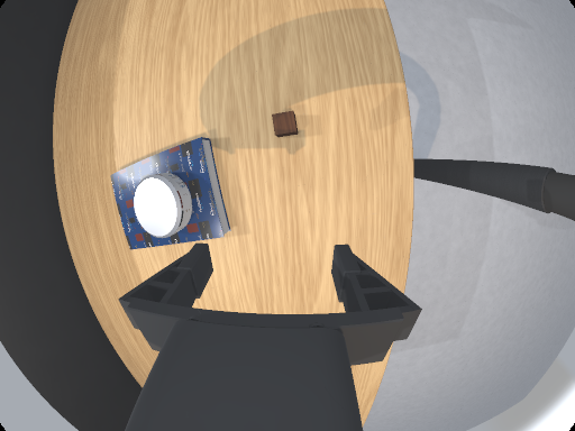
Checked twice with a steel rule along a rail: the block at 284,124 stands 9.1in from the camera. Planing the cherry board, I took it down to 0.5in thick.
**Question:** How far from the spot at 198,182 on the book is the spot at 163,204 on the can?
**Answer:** 2in

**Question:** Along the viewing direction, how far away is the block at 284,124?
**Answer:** 9.1in

